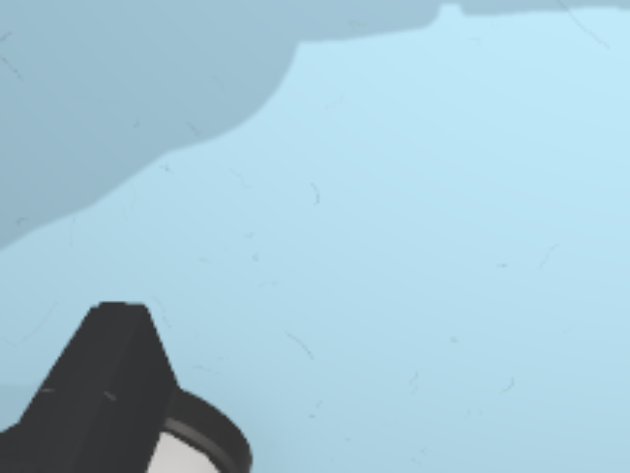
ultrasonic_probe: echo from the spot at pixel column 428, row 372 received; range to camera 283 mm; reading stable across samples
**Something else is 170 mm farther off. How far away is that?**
453 mm

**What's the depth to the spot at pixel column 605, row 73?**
202 mm

